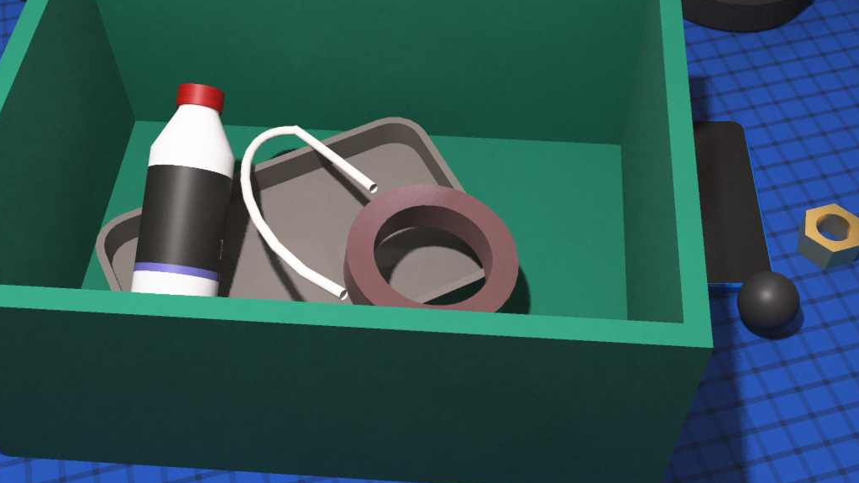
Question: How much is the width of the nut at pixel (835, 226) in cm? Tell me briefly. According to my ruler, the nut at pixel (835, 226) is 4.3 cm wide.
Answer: Based on your figure, 4.3cm.

